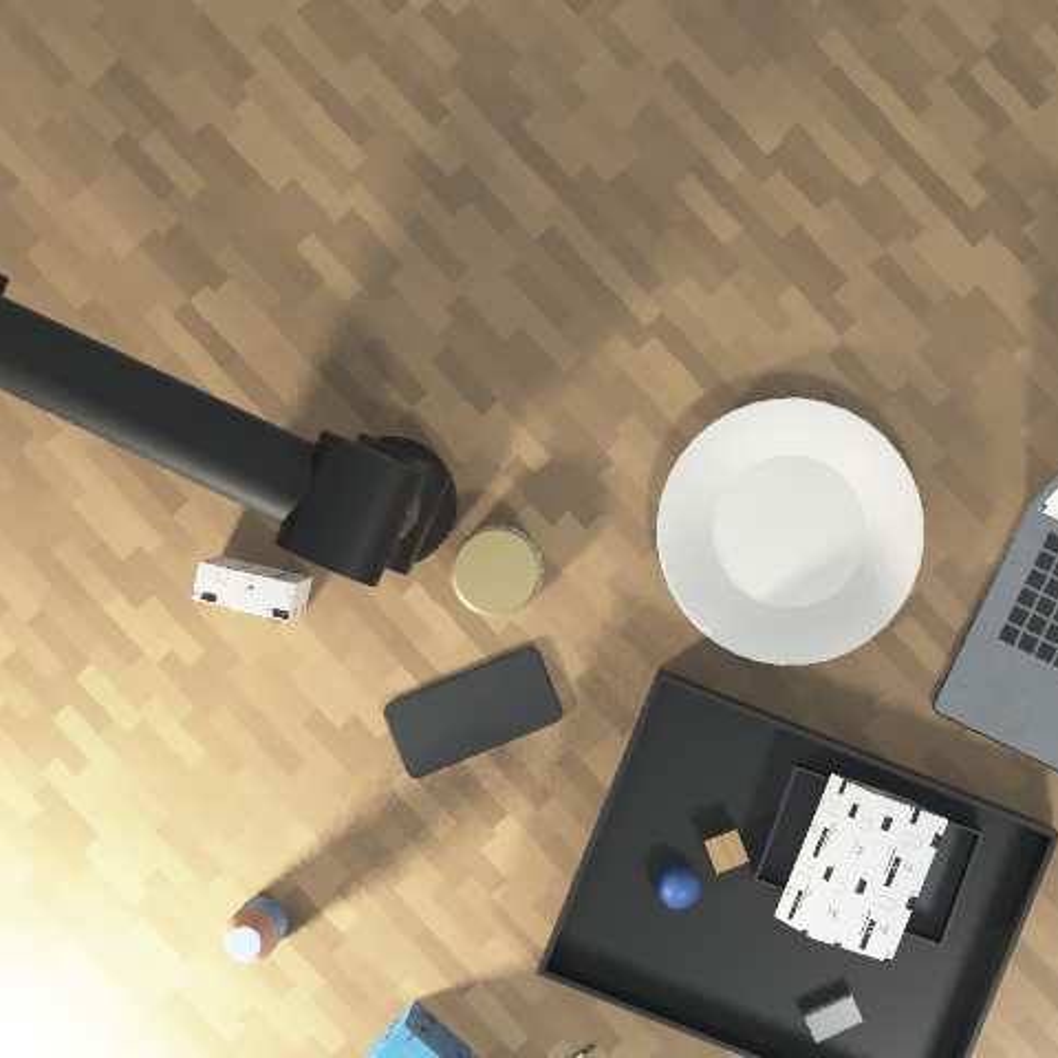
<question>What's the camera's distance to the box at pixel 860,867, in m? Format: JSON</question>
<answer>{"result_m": 3.52}</answer>
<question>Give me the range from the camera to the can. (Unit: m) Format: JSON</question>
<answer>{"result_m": 3.58}</answer>
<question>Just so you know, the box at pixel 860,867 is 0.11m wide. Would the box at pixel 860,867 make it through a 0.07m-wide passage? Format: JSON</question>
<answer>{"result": false}</answer>
